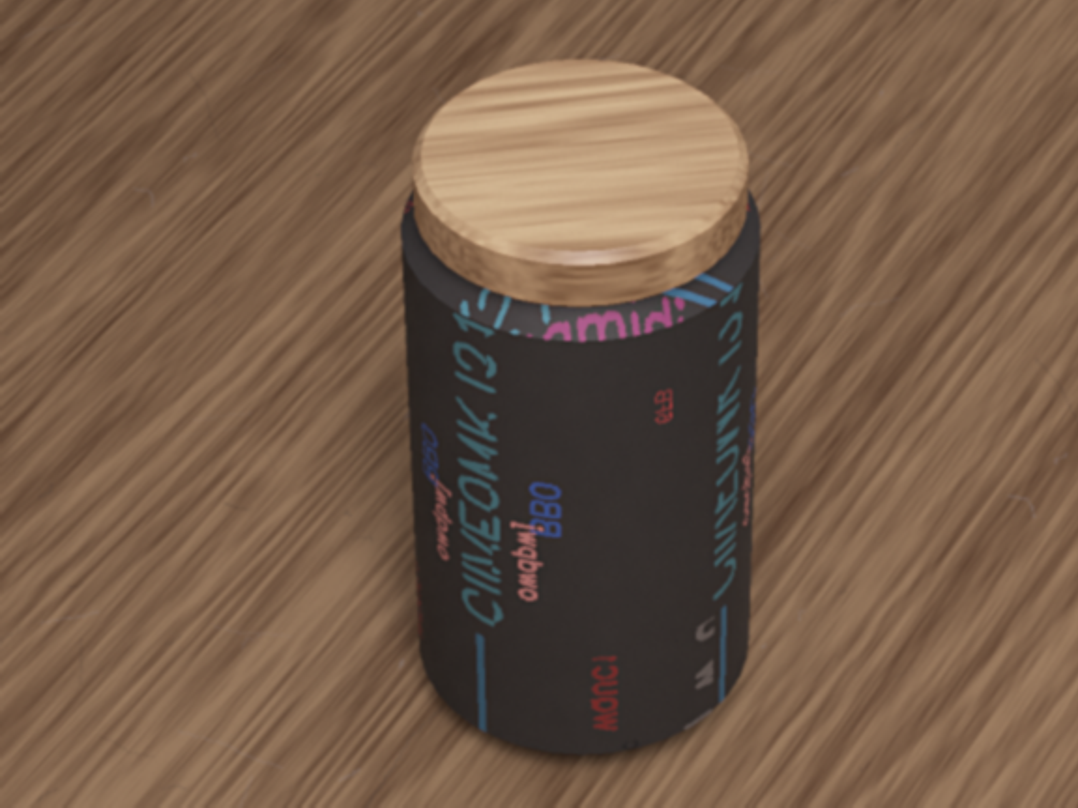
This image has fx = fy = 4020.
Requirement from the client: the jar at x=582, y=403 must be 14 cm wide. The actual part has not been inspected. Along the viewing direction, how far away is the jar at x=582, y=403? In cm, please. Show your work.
True size ~ 7.7 cm
Opposite edges: (408, 406), (755, 406)
Size in the image = 755 - 408 = 347 px
Distance = focal length * true size / size in the image = 4020 * 7.7 / 347 = 89.2 cm
